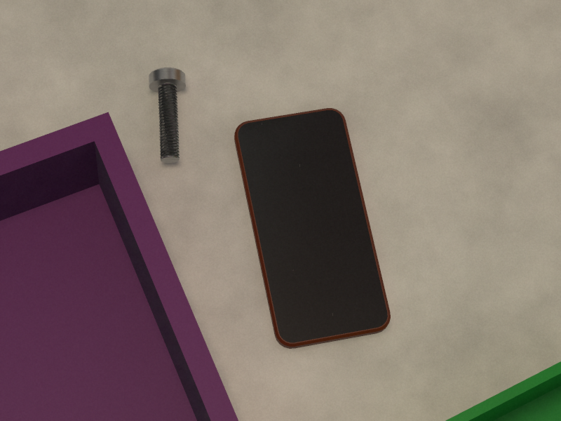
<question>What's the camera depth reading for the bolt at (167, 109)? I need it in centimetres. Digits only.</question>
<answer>94.3</answer>
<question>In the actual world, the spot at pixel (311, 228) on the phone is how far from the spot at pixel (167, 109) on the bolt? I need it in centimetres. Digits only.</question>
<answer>11.5</answer>
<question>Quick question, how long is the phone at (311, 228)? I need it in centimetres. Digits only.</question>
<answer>14.6</answer>
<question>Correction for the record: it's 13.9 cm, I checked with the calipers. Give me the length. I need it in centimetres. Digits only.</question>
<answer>13.9</answer>
